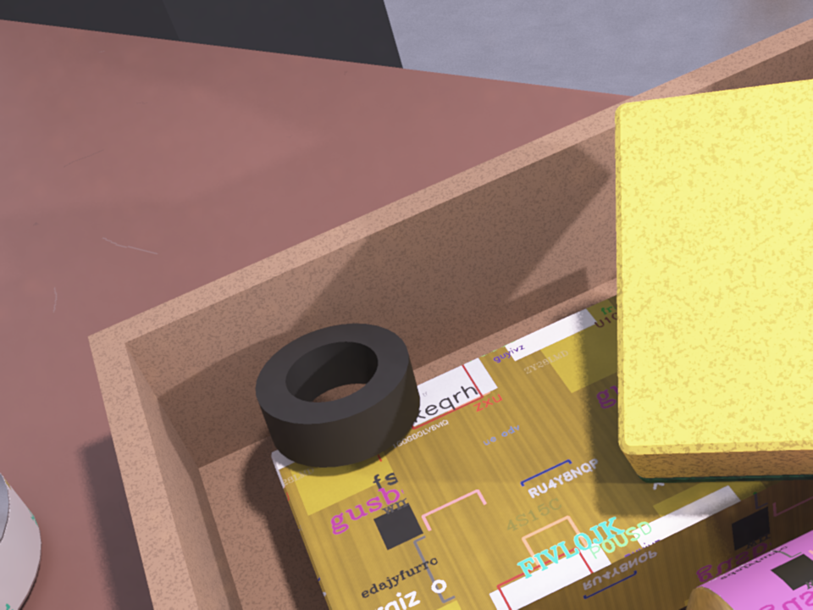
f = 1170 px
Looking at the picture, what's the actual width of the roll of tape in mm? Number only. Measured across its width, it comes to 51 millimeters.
51
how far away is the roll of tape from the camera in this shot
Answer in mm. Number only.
369
